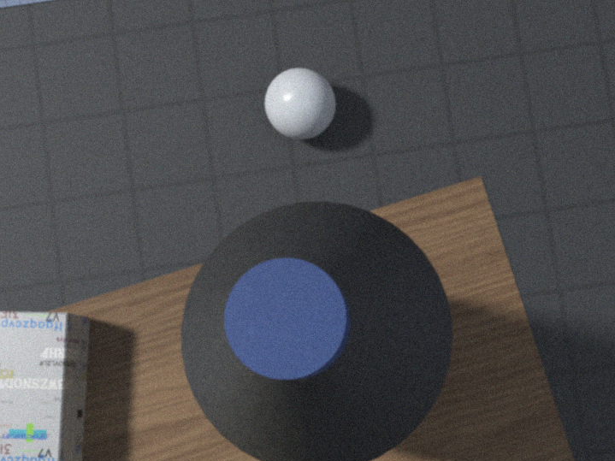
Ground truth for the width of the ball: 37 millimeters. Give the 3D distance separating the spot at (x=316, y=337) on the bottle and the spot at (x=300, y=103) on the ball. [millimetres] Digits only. 309
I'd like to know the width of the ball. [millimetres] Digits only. 37
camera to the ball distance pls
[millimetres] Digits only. 533
